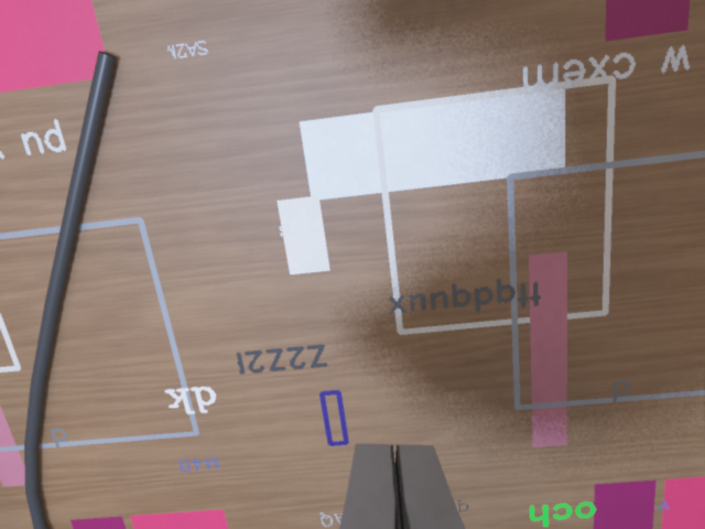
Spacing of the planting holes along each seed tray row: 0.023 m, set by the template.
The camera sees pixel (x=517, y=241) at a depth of 0.183 m.
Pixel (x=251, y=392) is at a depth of 0.208 m.
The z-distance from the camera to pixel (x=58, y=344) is 0.205 m.
